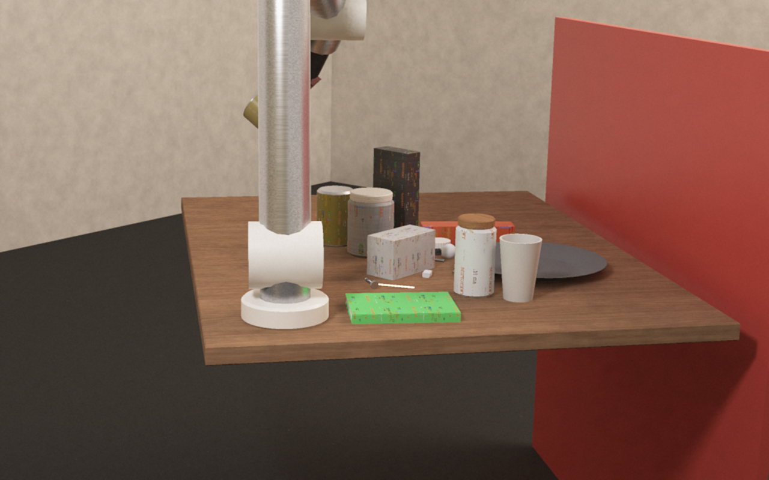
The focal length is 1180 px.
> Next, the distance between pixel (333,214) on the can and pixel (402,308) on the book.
Around 0.47 m.
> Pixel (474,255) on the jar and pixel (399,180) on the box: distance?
~0.4 m
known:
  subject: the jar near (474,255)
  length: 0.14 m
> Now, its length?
According to the information above, 0.14 m.
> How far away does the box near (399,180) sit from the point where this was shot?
The depth is 2.28 m.
